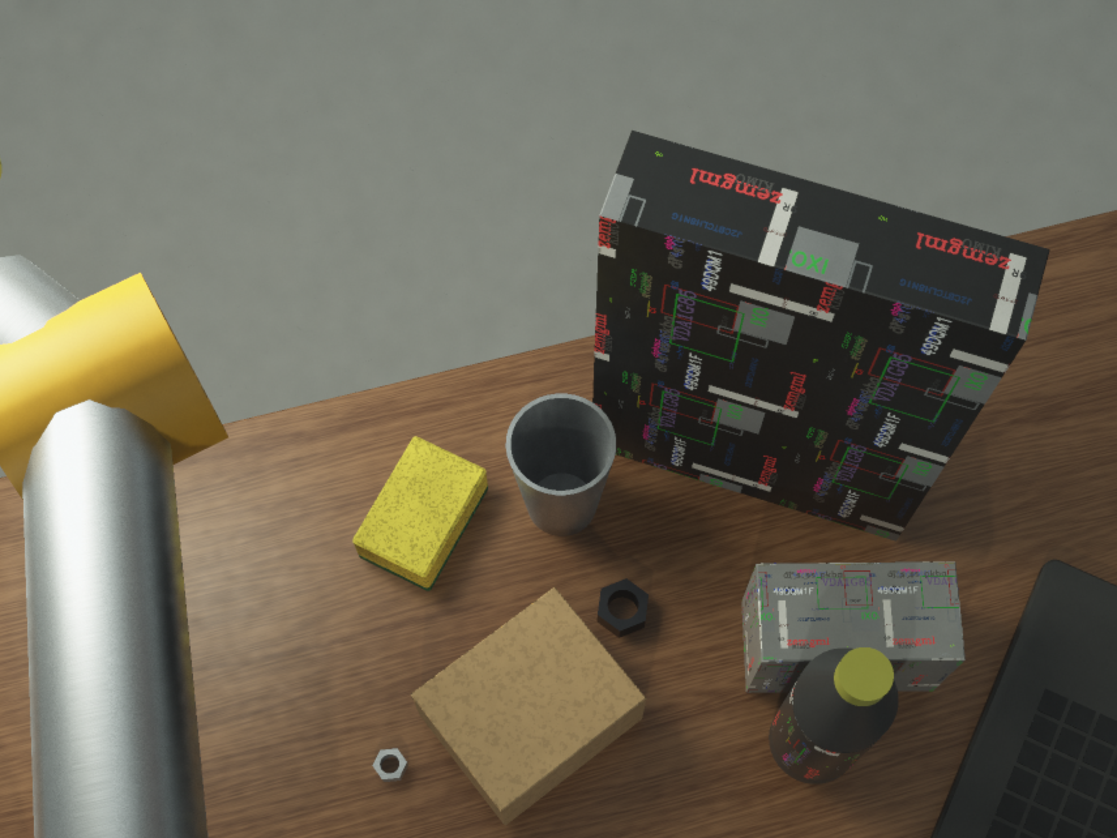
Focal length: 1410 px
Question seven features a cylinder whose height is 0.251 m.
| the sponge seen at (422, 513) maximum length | 0.091 m. |
